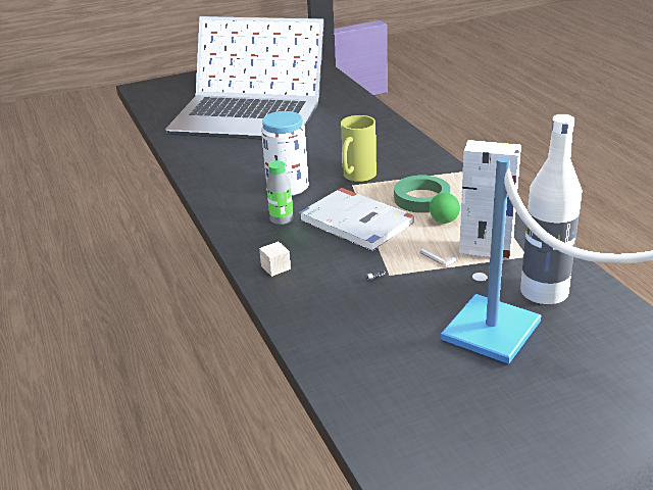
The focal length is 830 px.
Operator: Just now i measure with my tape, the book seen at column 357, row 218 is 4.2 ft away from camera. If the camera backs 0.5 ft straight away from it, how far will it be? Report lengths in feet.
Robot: 4.7 ft.
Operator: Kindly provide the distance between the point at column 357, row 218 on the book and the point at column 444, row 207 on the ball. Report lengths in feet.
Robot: Approximately 0.4 ft.
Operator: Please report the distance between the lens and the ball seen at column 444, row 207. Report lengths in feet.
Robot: Approximately 4.1 ft.
